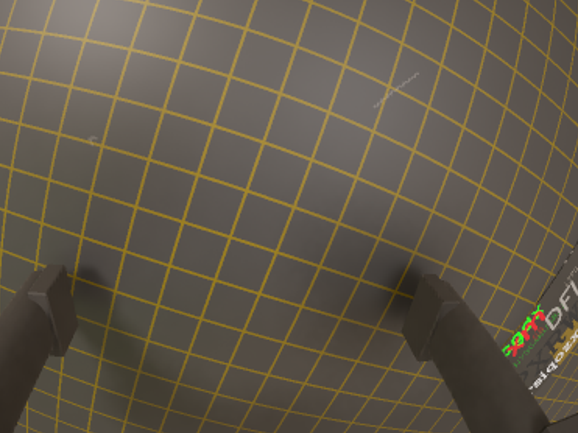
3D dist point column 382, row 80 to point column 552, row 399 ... 19 centimetres
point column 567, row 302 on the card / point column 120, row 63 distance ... 20 centimetres
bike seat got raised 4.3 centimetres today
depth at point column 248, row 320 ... 11 centimetres
